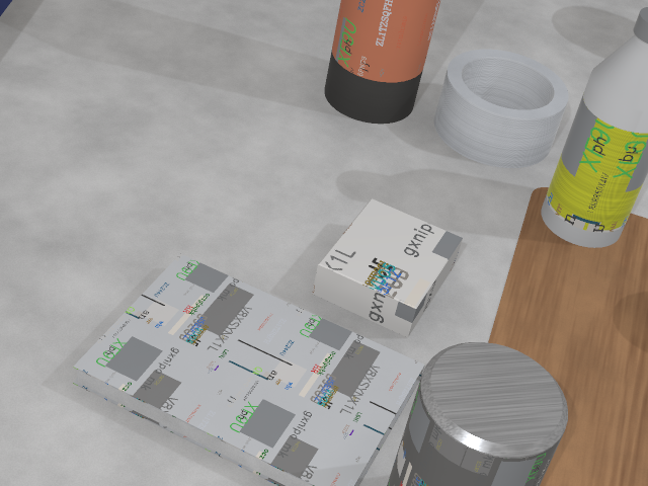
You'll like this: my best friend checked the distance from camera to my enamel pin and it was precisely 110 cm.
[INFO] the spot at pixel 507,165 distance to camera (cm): 88.6
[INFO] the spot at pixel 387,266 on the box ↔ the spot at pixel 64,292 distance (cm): 20.8
